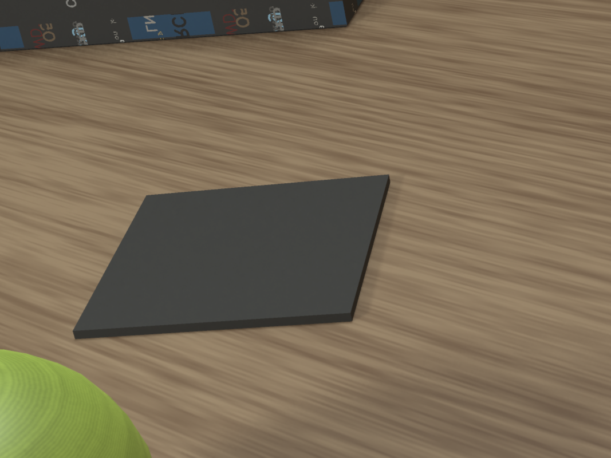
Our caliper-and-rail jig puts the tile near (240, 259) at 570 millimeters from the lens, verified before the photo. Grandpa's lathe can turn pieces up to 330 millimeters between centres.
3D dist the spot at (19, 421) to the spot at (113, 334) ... 184 millimeters
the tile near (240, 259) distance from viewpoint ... 570 millimeters
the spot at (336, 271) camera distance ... 550 millimeters
